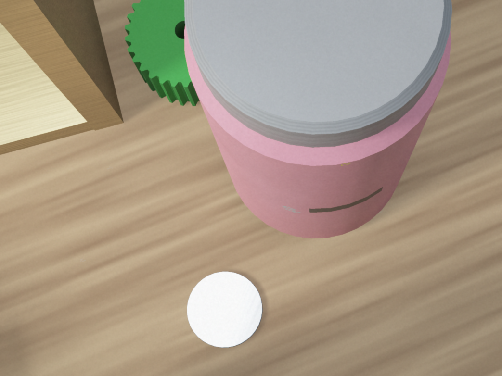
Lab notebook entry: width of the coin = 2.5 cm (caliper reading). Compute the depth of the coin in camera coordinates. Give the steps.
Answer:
Actual size ≈ 2.5 cm (your figure)
Edge pixels: (186, 309), (262, 309)
Apparent size = 262 - 186 = 76 px
Focal length ≈ 930 px
Distance = focal length * actual size / apparent size = 930 * 2.5 / 76 = 30.6 cm
